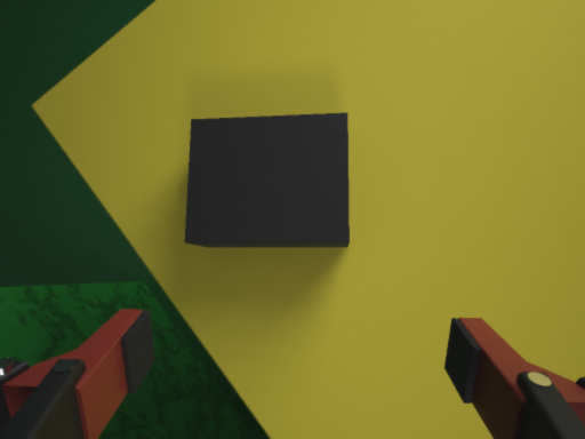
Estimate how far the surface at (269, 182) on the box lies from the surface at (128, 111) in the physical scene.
Approx. 20.7 centimeters
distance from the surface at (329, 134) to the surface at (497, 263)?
Approx. 19.5 centimeters
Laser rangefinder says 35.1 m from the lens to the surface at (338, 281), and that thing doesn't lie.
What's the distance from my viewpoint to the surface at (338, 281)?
That 35.1 m doesn't fit this picture. I'd estimate 35.1 centimeters.
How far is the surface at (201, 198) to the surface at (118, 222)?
Approx. 12.9 centimeters
